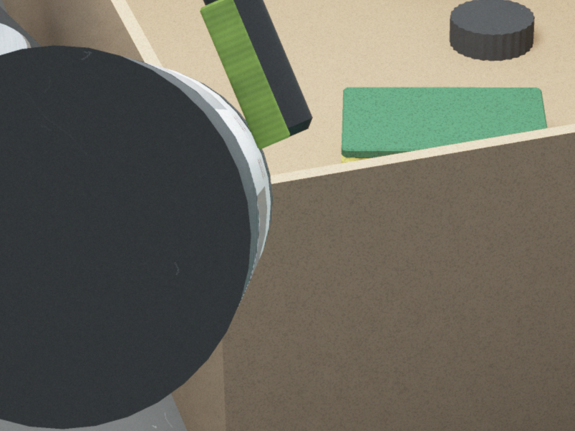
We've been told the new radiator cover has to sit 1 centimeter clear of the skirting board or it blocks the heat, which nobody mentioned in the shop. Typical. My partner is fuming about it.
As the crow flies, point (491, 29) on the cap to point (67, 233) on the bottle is 93 centimeters.
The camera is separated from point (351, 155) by 106.3 centimeters.
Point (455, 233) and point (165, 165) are 50.8 centimeters apart.
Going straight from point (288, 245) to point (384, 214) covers 4.1 centimeters.
